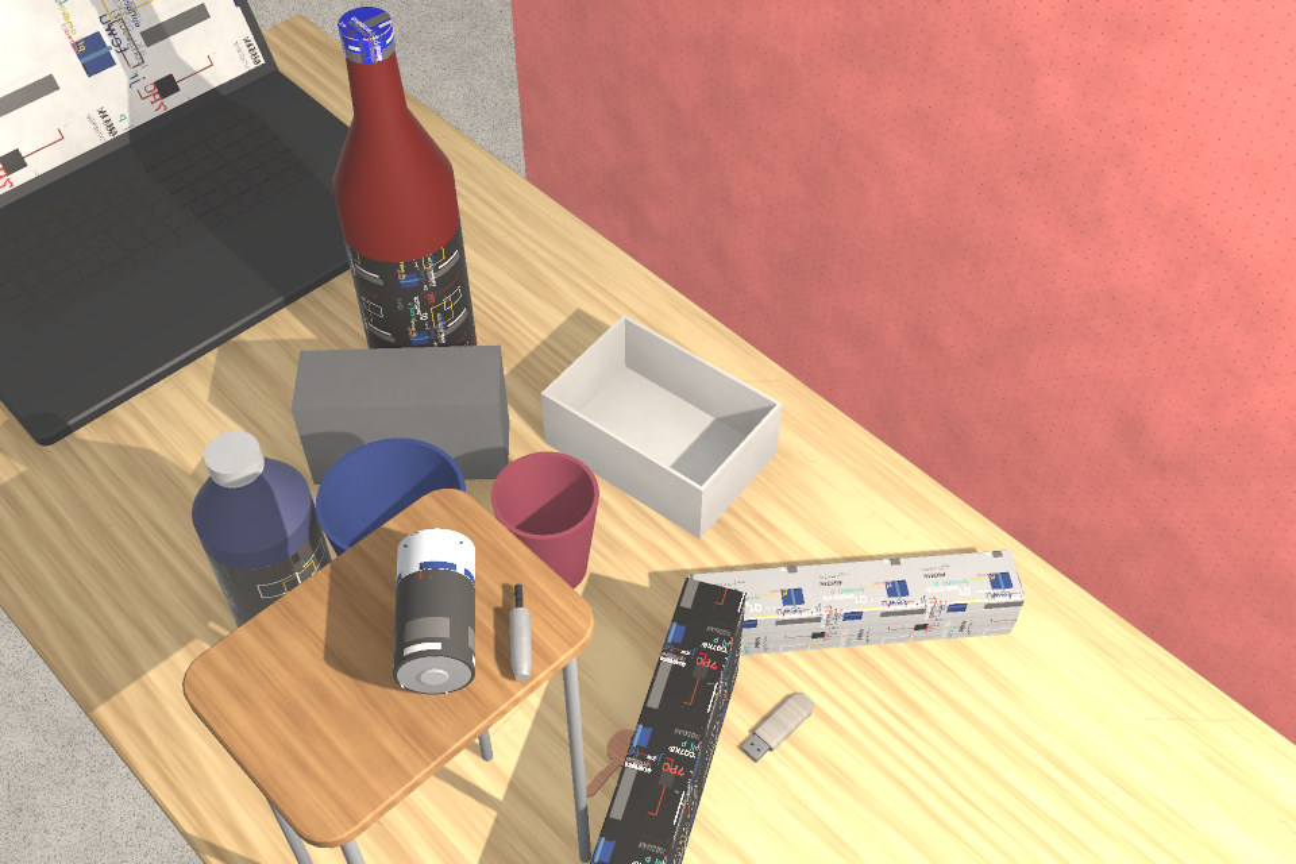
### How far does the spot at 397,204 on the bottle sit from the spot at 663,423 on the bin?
It comes to 252 millimetres.

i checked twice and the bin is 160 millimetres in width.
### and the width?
160 millimetres

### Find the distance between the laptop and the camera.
1231 millimetres from the camera.

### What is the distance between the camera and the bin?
That's 1089 millimetres.

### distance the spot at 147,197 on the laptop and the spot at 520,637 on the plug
Straight line: 760 millimetres.

